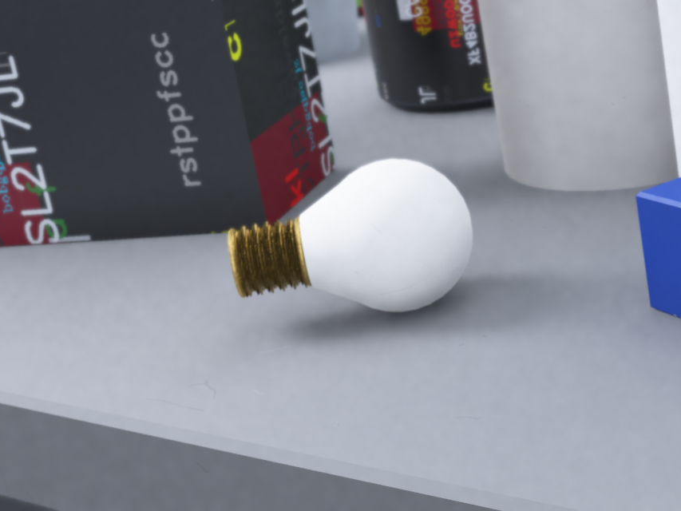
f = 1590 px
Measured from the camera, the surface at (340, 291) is 36.1 centimetres away.
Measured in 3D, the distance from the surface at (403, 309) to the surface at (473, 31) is 18.3 centimetres.
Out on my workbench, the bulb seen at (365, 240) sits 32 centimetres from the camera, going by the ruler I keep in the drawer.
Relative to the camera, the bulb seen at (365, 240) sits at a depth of 32 centimetres.
